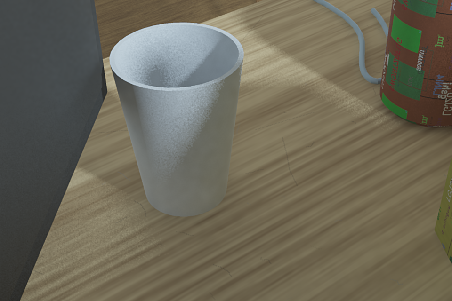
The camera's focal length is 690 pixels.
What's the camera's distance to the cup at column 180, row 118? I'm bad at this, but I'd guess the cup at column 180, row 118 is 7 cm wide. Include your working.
Actual span ≈ 7.1 cm
Edge pixels: (129, 132), (237, 103)
Span in the image = √((237 − 129)² + (132 − 103)²) = 112 px
Depth = focal length × actual span ÷ span in the image = 690 × 7.1 ÷ 112 = 43.7 cm
